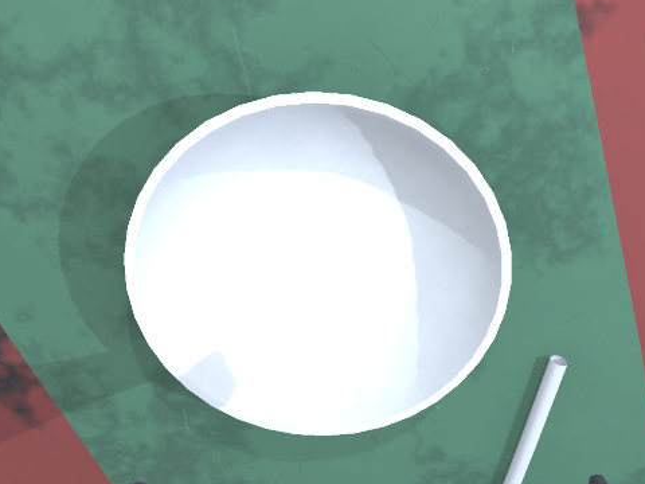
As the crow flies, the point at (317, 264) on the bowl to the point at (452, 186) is 5.7 cm.
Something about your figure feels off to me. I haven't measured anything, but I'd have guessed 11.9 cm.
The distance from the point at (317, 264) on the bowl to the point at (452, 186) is 5.7 cm.
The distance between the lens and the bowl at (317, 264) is 23.4 cm.
